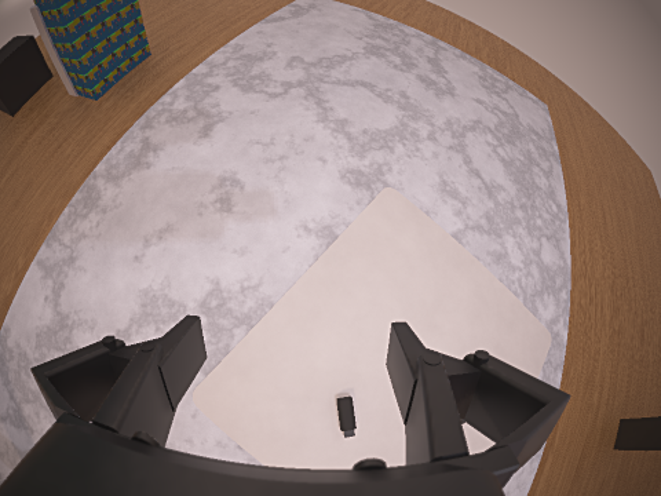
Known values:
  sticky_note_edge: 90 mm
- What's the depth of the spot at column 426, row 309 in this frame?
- 392 mm
